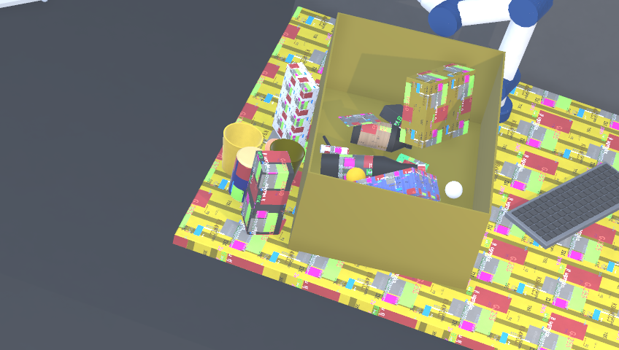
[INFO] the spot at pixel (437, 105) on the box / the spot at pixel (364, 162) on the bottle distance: 0.26 m
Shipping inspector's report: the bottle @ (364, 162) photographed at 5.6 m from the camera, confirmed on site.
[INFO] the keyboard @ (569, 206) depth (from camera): 5.8 m
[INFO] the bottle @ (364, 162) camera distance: 5.6 m
